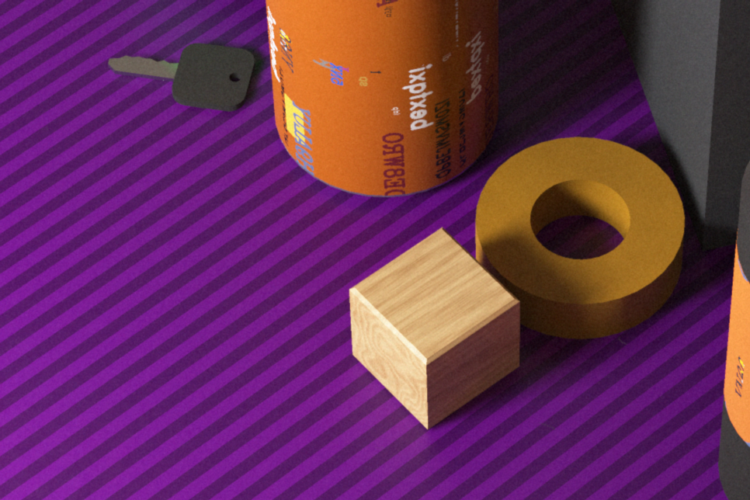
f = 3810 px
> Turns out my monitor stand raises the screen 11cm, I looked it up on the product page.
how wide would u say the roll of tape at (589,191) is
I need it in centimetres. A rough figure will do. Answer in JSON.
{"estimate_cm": 7}
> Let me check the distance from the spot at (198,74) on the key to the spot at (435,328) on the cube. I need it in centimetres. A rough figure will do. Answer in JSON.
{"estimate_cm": 16}
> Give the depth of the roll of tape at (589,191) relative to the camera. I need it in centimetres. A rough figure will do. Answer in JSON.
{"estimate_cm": 123}
